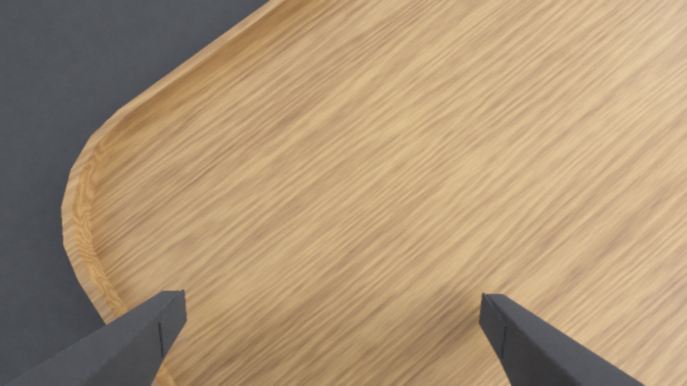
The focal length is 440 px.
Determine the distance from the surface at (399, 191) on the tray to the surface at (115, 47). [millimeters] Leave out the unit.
139

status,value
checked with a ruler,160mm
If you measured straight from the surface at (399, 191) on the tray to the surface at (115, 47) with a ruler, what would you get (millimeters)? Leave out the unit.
160

